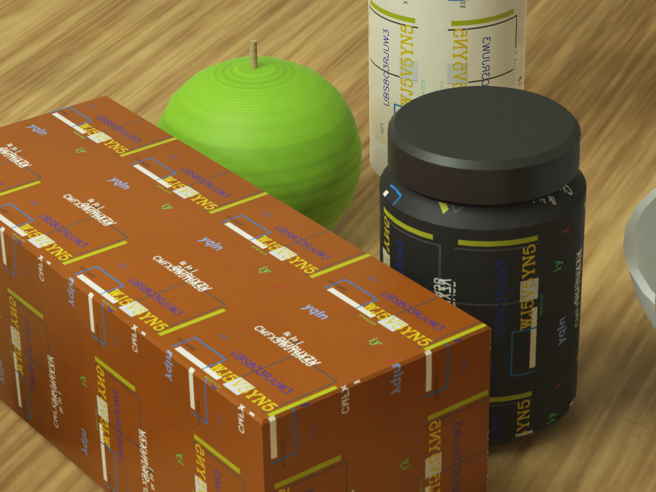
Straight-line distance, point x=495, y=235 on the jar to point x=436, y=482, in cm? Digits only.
7.4
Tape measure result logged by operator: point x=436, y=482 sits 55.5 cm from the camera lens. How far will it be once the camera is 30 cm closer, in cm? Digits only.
25.5
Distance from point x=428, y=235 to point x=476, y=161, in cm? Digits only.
2.8
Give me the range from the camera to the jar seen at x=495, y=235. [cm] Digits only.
57.3
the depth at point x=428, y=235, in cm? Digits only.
58
